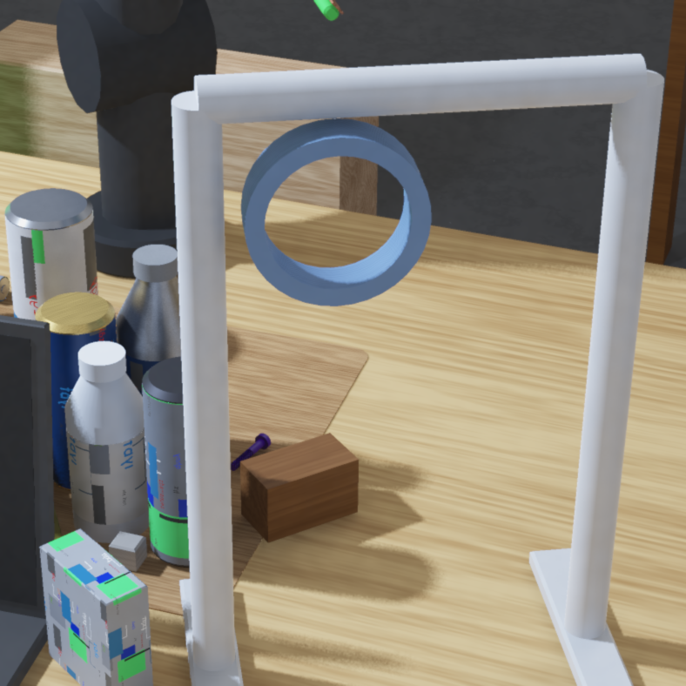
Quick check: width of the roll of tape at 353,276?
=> 9.5 cm
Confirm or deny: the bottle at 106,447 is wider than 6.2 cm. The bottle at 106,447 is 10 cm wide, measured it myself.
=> yes
